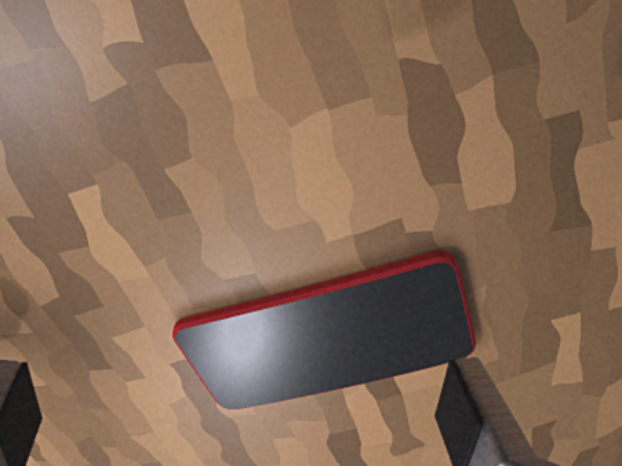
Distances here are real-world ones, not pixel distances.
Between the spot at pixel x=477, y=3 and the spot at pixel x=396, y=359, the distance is 17.8 cm.
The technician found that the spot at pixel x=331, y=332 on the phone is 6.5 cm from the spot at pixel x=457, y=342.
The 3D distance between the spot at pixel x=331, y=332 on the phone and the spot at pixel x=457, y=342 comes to 6.5 cm.
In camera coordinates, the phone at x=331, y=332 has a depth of 28.6 cm.
